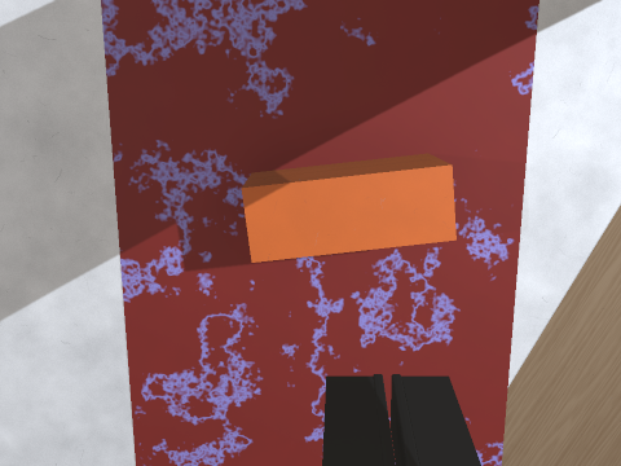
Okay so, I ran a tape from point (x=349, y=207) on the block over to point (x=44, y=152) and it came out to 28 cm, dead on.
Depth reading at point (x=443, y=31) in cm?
50.7 cm from the camera.
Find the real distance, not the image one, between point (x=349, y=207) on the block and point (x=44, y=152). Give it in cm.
It comes to 28 cm.
